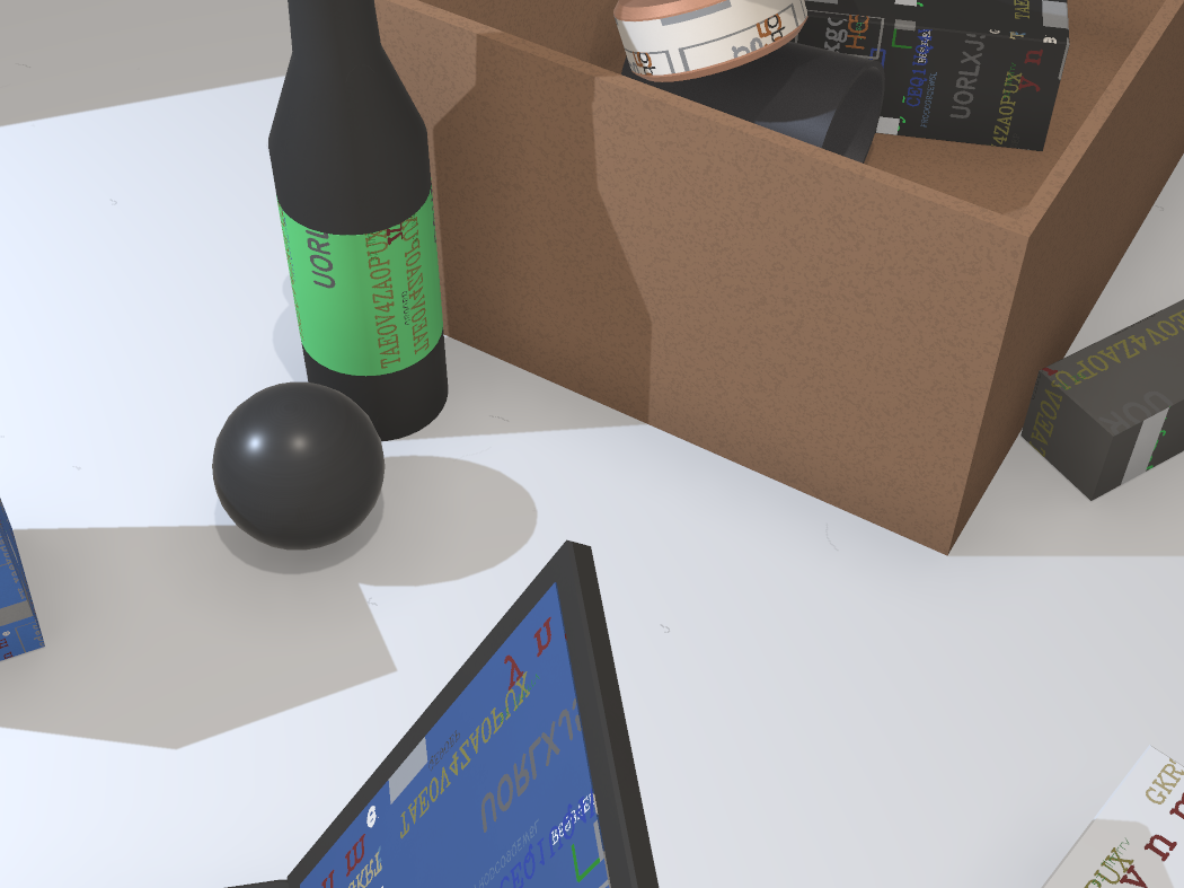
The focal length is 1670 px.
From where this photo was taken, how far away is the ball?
Close to 627 mm.
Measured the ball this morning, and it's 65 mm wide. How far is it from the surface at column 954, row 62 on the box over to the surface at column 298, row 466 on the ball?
407 mm
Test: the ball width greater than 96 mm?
No.
